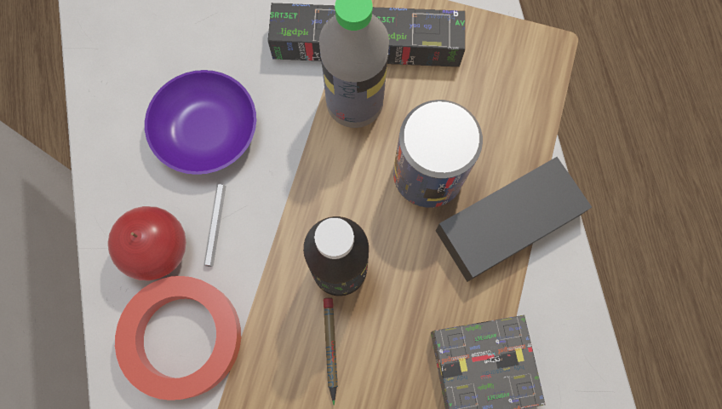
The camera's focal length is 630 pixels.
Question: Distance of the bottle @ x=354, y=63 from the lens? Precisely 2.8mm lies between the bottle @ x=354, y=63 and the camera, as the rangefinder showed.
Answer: I think there's been a mix-up: it looks like 542mm, not 2.8mm.

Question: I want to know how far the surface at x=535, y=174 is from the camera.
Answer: 627mm

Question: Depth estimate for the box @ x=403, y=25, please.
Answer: 660mm

